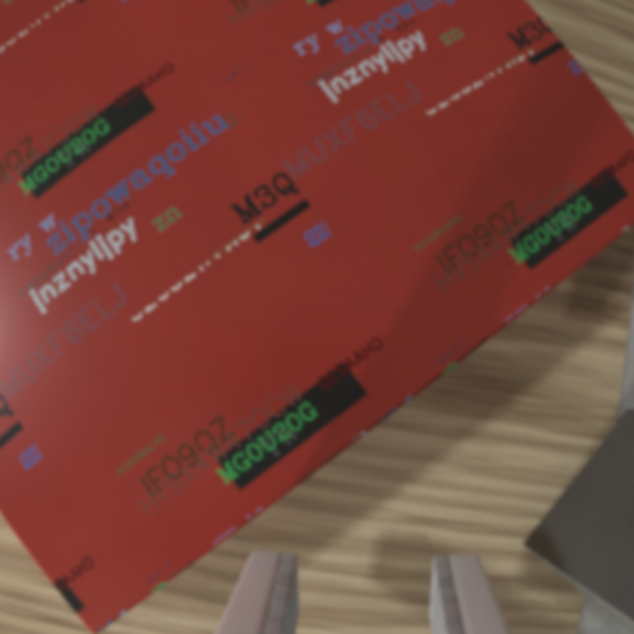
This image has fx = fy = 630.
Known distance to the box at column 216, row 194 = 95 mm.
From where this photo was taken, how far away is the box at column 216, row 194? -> The depth is 95 mm.
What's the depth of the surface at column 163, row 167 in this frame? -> That's 95 mm.
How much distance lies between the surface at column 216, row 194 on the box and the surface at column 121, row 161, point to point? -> I get 17 mm.
